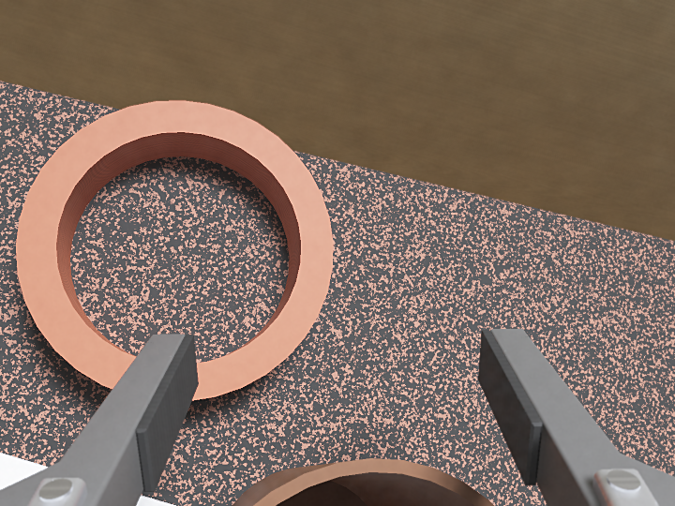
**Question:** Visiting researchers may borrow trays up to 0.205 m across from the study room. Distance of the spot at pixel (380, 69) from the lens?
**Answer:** 0.624 m

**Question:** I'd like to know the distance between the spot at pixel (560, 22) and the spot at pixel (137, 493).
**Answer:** 0.517 m

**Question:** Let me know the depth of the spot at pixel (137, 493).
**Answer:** 0.109 m

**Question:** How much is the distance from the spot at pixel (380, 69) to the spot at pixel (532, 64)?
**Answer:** 0.151 m

